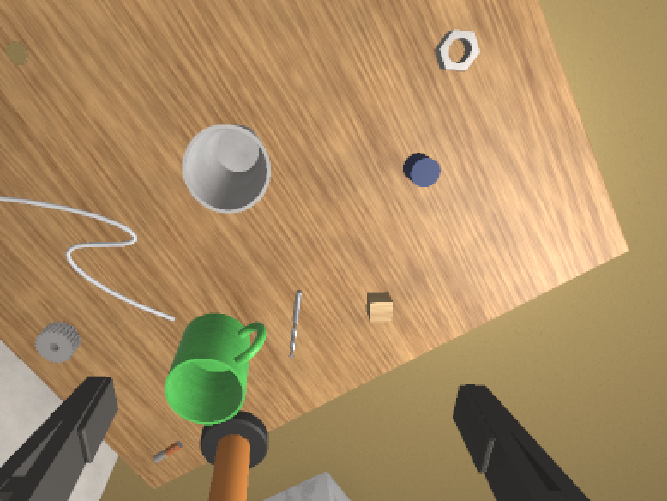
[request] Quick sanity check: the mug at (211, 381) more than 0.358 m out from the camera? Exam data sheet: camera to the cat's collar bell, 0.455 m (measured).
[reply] yes
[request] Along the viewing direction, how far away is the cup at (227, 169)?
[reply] 0.461 m
